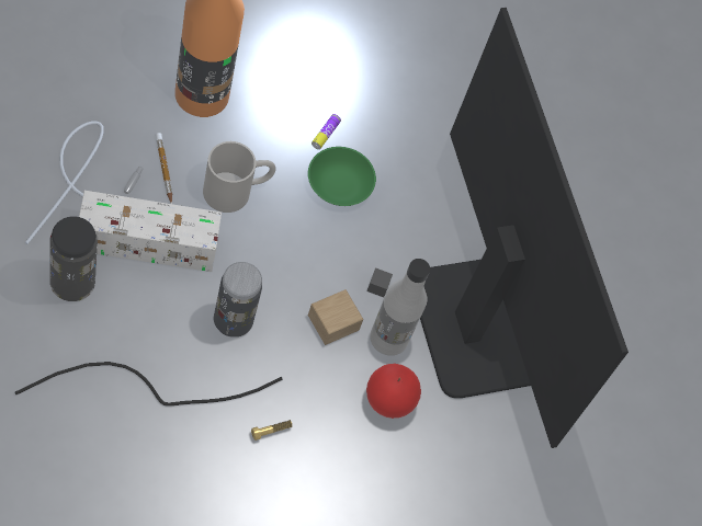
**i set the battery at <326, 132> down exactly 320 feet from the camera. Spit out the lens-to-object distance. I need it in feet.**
That 320 feet doesn't fit this picture. I'd estimate 8.5 feet.

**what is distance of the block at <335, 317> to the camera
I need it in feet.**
The block at <335, 317> sits about 7.9 feet away.

